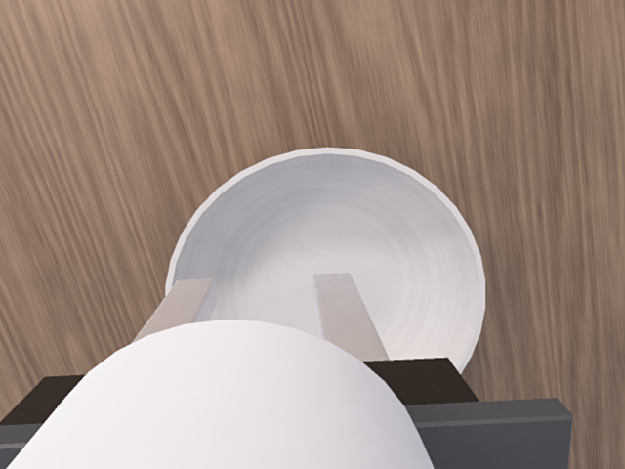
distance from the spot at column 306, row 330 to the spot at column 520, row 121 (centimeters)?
16.9cm
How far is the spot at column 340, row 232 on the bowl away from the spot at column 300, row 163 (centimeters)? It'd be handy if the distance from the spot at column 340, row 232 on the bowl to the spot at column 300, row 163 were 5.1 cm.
5.3cm
